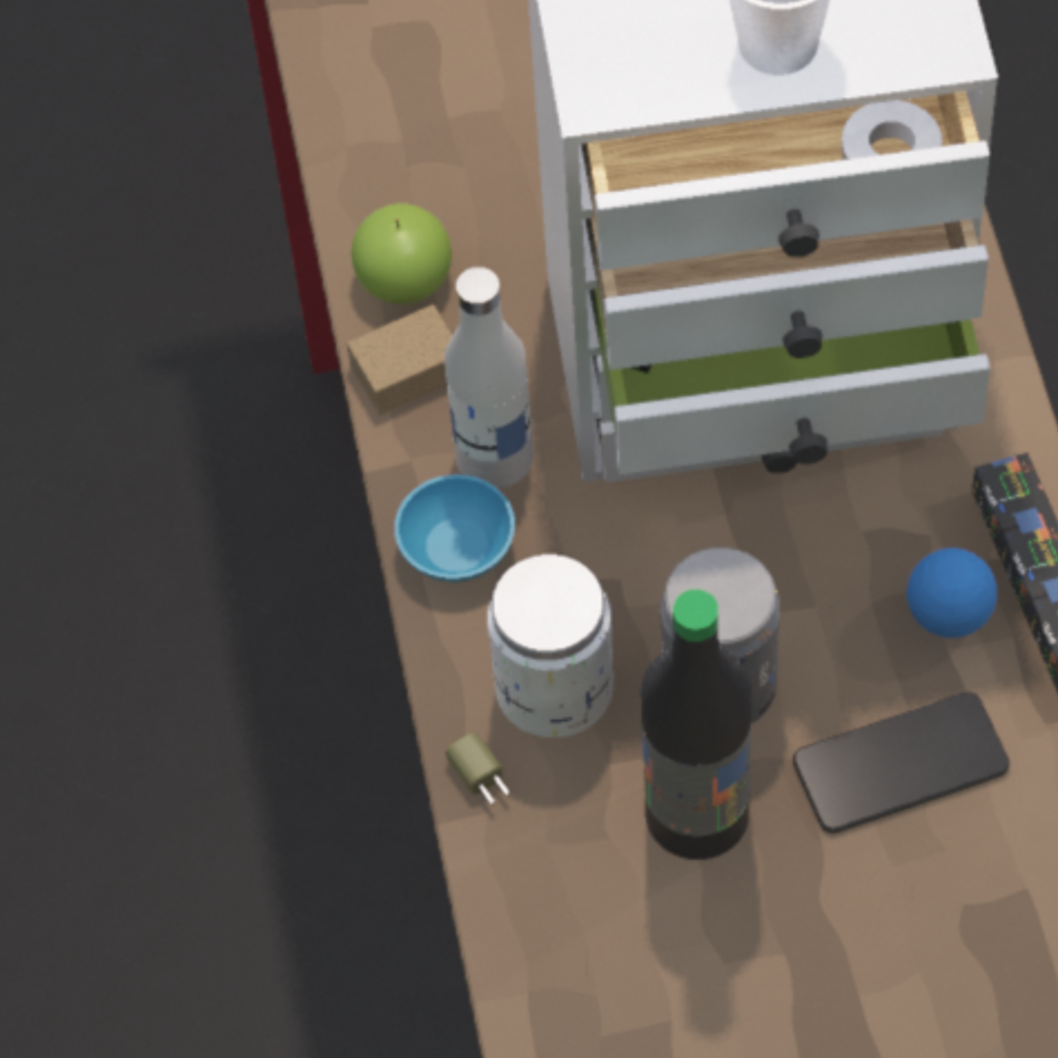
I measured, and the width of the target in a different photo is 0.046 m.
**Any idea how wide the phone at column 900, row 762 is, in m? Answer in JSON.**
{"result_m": 0.07}

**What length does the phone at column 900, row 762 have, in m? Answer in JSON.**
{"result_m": 0.15}

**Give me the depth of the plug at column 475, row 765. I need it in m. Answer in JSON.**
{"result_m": 2.56}

